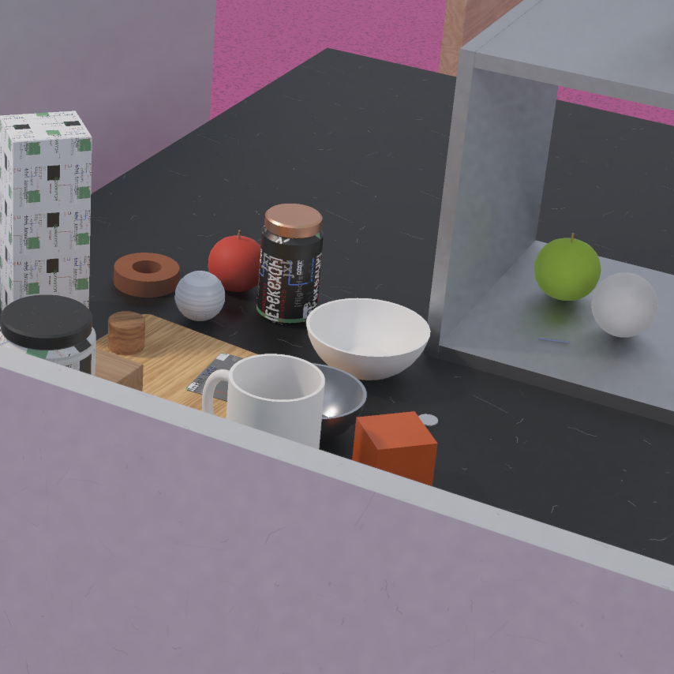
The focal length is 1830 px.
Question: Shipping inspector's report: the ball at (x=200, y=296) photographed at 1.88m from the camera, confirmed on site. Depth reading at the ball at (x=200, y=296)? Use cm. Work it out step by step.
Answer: Depth ~ 188.0 cm, as given
No estimate is needed, so the answer is 188.0 cm.
